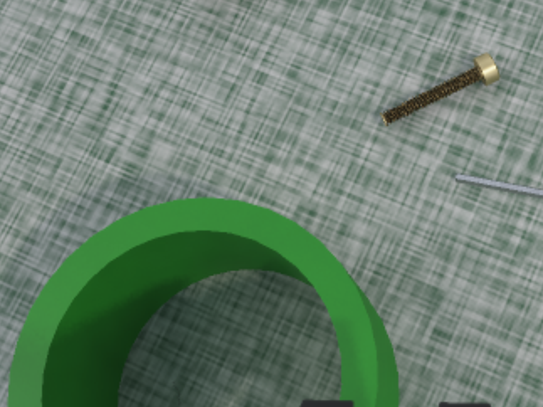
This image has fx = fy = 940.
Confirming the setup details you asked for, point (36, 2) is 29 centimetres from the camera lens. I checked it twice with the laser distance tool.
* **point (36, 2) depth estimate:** 29 centimetres
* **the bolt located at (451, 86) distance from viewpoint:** 25 centimetres
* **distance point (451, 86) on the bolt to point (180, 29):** 8 centimetres
